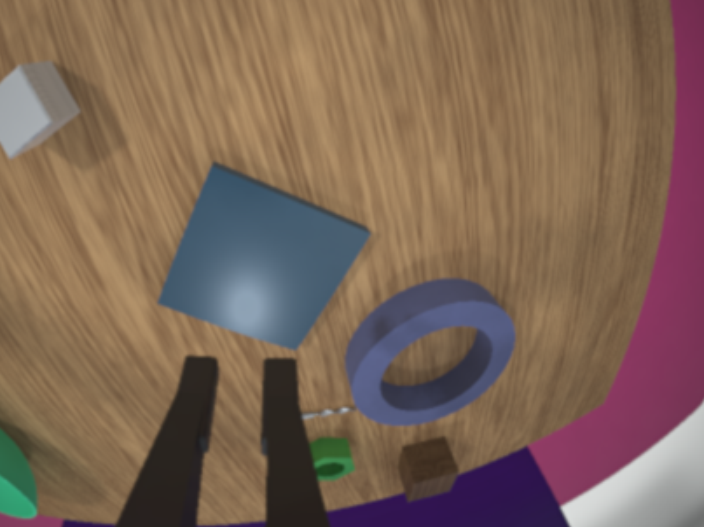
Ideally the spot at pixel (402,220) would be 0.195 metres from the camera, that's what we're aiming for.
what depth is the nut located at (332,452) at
approximately 0.279 metres

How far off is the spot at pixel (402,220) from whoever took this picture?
approximately 0.203 metres

